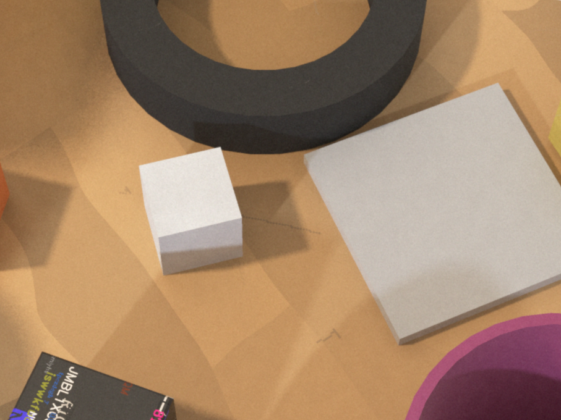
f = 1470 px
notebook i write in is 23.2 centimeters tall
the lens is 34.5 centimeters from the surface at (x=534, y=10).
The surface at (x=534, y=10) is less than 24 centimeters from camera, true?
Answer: No.
